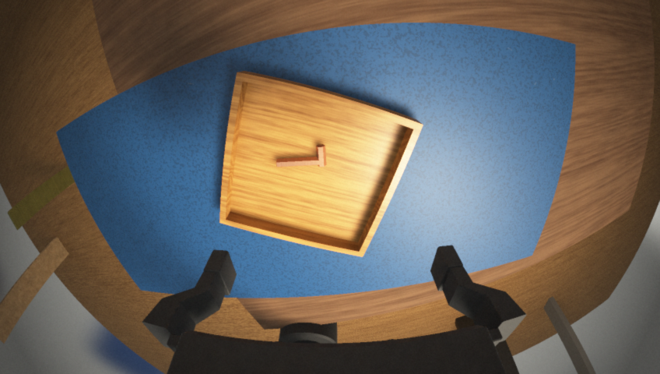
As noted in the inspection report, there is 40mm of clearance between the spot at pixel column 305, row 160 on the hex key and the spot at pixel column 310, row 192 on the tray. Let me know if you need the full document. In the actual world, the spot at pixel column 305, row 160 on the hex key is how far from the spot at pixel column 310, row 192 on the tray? 40mm
